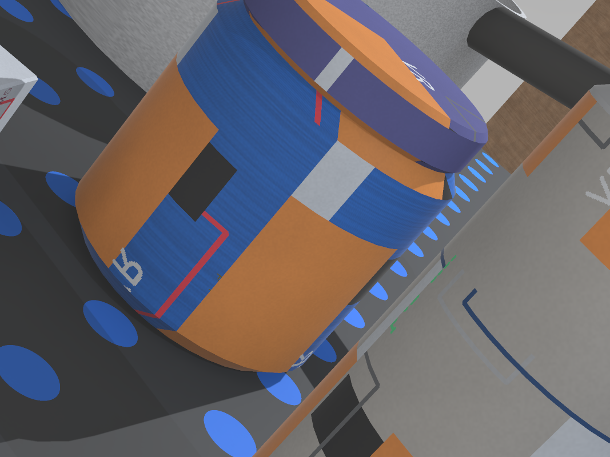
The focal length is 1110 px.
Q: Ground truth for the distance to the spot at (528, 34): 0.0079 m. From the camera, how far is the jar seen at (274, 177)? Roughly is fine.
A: 0.28 m
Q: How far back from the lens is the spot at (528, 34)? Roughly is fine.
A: 0.0079 m can't be right. It looks like about 0.45 m.
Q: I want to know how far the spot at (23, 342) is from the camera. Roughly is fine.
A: 0.26 m
